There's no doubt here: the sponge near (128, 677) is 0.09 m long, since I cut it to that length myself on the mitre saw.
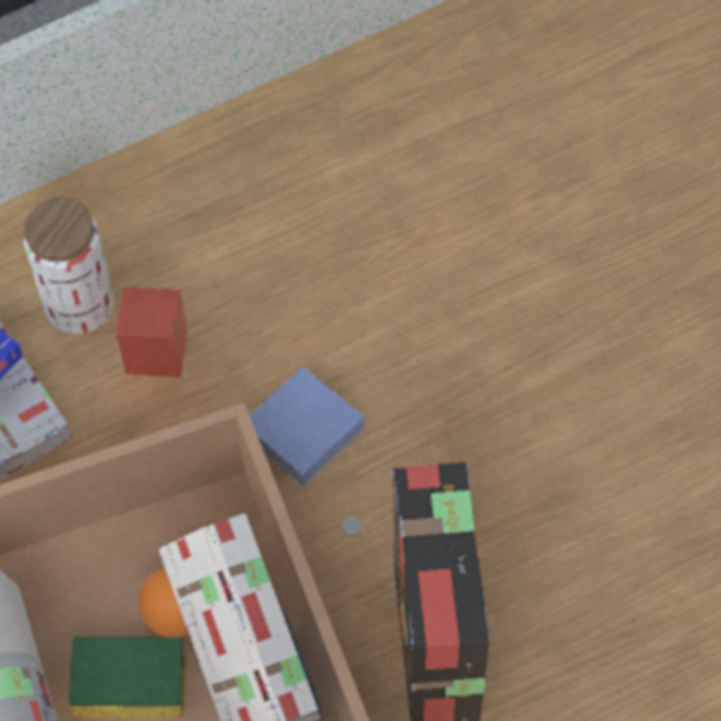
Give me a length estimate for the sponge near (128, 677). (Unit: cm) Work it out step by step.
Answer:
Physical size = 9.0 cm, as given
So the length is 9.0 cm.
